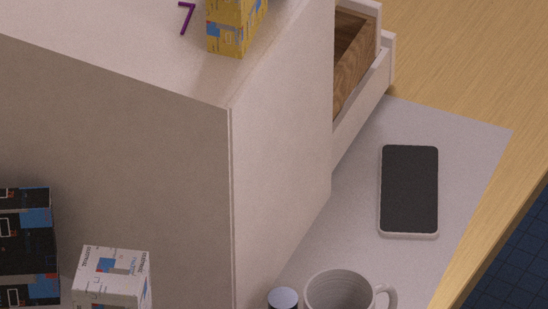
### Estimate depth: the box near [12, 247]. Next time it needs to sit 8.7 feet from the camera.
It's about 8.4 feet away.

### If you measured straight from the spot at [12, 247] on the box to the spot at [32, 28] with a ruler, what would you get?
Close to 0.9 feet.

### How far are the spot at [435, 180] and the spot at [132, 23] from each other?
My estimate is 1.7 feet.

